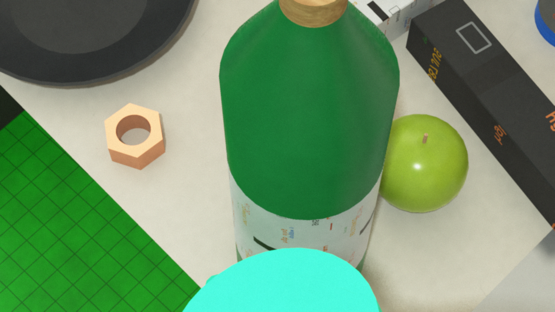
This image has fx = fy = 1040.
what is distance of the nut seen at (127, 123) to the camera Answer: about 75 cm
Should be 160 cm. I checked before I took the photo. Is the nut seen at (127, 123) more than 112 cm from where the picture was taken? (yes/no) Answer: yes
